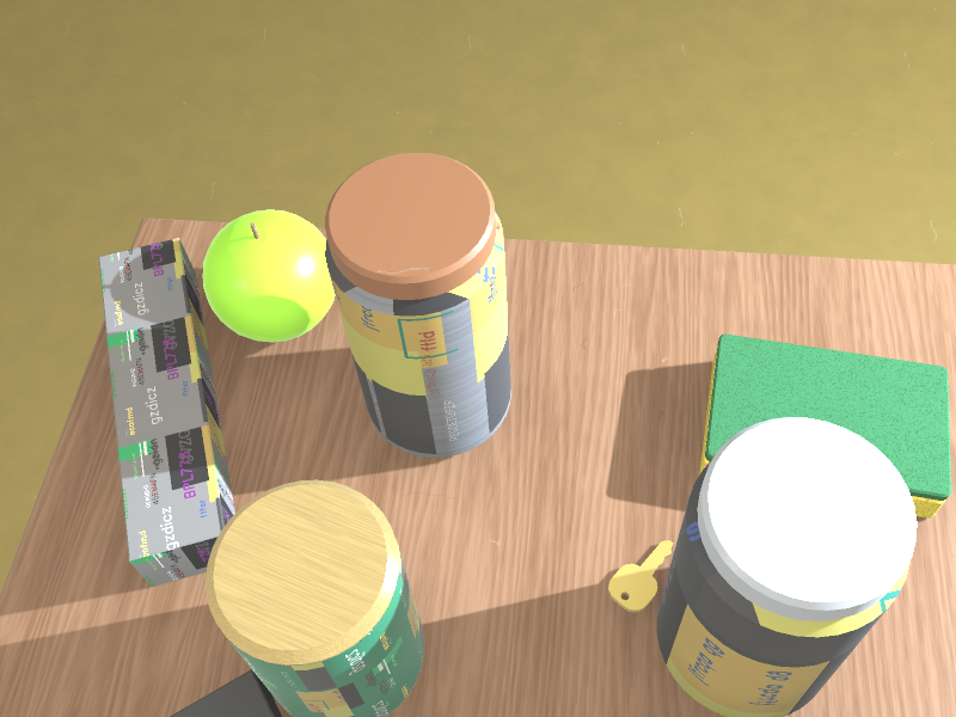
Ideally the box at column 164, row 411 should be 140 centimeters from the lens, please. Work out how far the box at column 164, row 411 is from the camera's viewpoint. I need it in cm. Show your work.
Actual span ≈ 4.9 cm
Endpoints: (115, 417), (216, 407)
Apparent span = √((216 − 115)² + (417 − 407)²) = 101 px
Focal length ≈ 1030 px
Distance from the camera = focal length × actual span / apparent span = 1030 × 4.9 / 101 = 50.0 cm
